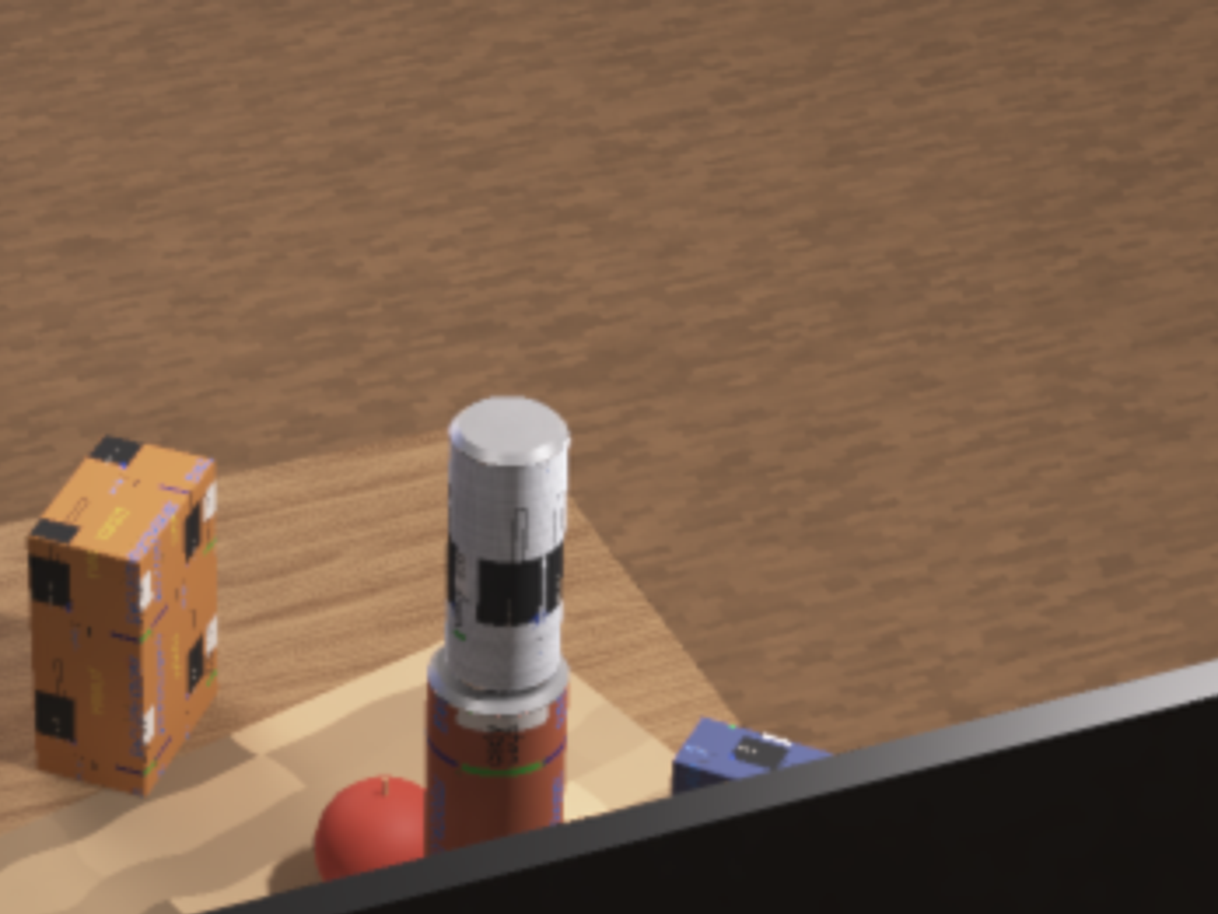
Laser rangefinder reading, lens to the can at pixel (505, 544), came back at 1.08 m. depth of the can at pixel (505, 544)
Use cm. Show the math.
Distance from the camera = 108.0 cm (your figure)
There's nothing to calculate: the depth is 108.0 cm.
